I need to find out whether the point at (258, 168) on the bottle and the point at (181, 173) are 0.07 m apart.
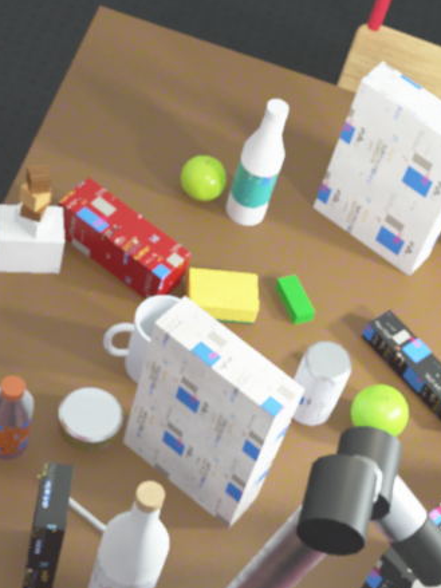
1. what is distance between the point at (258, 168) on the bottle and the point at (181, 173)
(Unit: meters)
0.15 m
